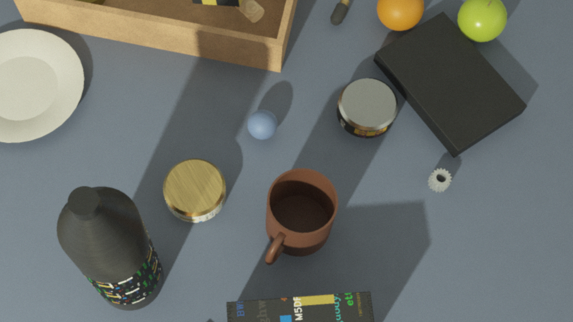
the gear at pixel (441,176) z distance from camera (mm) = 1070
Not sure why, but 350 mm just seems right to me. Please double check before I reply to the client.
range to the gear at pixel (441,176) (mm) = 1070
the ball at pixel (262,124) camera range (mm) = 1055
